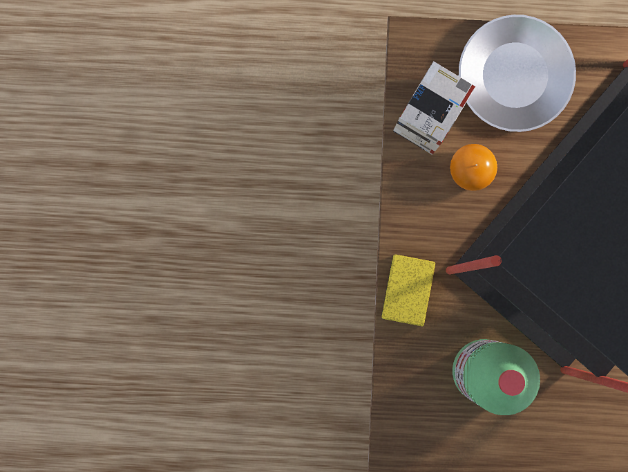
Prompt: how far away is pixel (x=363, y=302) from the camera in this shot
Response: 2.83 m

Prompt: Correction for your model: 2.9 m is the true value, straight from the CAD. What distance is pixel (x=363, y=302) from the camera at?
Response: 2.9 m

